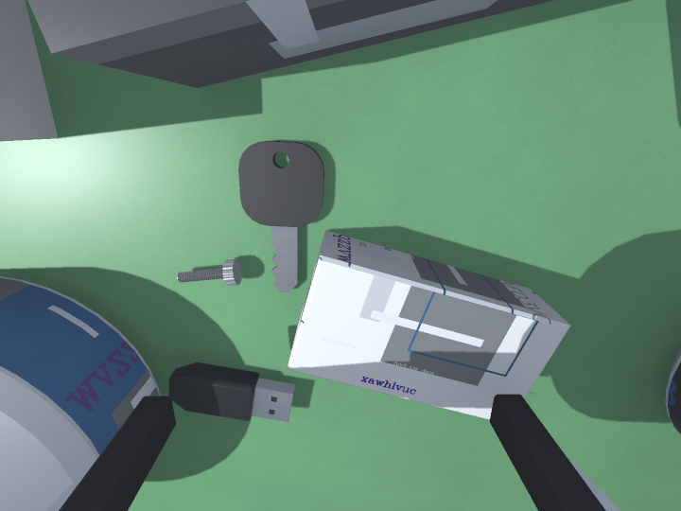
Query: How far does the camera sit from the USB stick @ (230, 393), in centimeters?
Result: 10.3cm
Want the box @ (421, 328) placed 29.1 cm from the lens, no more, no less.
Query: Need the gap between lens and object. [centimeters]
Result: 8cm
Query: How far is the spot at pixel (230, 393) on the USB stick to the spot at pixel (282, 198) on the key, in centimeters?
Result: 6.2cm
